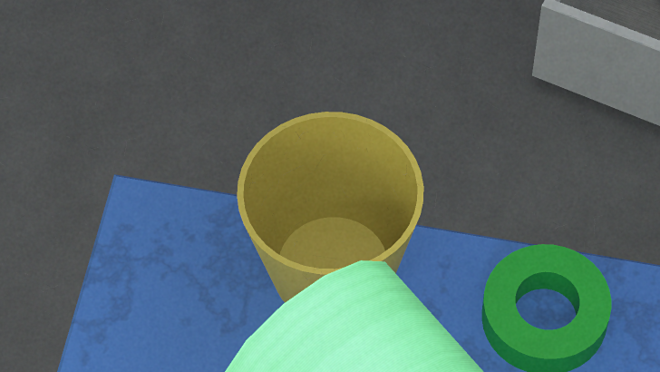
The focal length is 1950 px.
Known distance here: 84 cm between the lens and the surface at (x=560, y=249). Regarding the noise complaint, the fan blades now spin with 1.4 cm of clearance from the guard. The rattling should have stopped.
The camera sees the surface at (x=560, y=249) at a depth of 84 cm.
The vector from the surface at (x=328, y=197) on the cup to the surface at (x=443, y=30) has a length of 96.5 cm.
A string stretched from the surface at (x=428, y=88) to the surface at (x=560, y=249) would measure 93.7 cm.
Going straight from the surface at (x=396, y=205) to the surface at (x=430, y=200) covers 88.6 cm.
